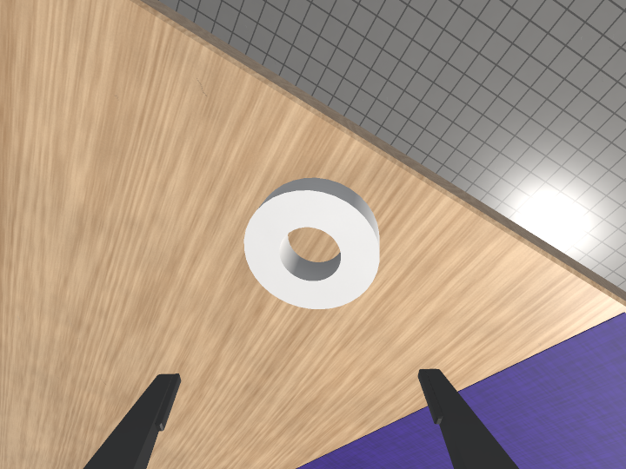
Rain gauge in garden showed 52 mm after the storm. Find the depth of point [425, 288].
188 mm.
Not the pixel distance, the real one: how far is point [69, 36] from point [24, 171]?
90 mm.
